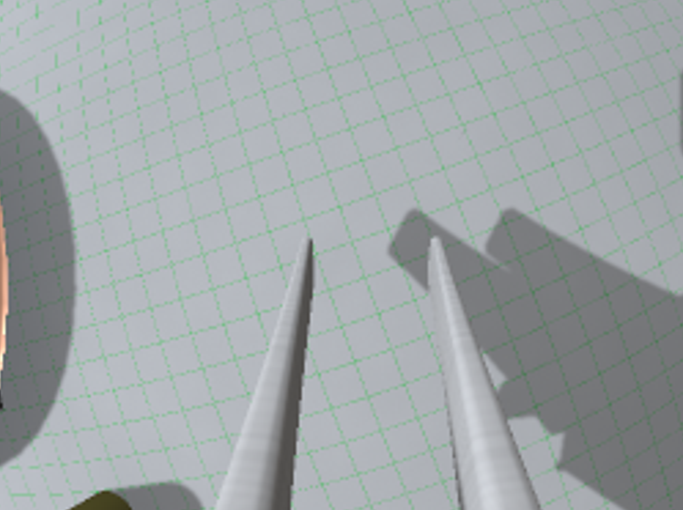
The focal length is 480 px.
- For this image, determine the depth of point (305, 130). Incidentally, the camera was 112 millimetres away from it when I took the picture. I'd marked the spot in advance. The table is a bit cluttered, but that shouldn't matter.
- 112 millimetres.
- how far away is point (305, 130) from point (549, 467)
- 100 millimetres.
